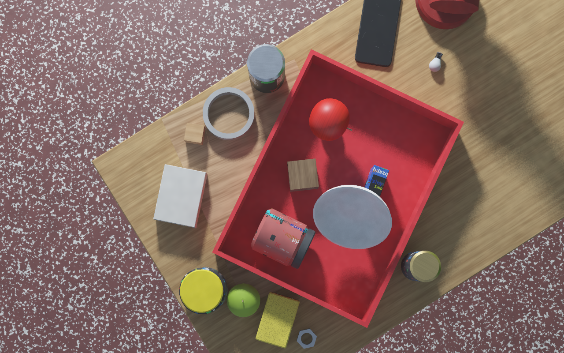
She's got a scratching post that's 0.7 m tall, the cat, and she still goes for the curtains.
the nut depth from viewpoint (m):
1.8
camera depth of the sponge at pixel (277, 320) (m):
1.8
